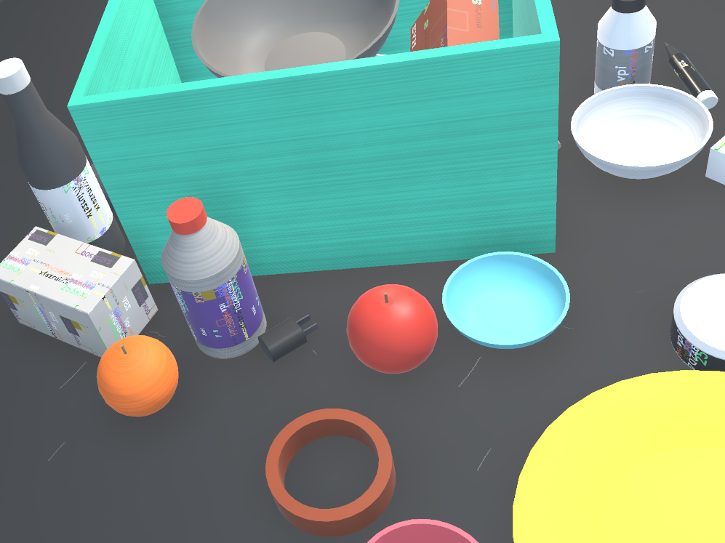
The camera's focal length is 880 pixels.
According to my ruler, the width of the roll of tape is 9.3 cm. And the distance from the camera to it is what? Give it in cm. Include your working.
Real span ≈ 9.3 cm (your figure)
Edges: (271, 492), (391, 452)
Span in pixels = √((391 − 271)² + (492 − 452)²) = 126 px
Depth = focal length × real span ÷ span in pixels = 880 × 9.3 ÷ 126 = 65.0 cm
